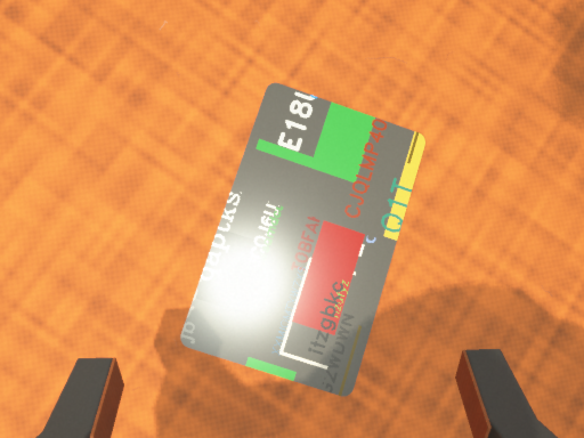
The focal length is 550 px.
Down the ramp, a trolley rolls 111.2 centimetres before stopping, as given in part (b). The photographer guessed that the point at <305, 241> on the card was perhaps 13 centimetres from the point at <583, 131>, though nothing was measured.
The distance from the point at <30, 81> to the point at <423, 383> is 15.1 centimetres.
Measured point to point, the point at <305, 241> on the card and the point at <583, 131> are 10.2 centimetres apart.
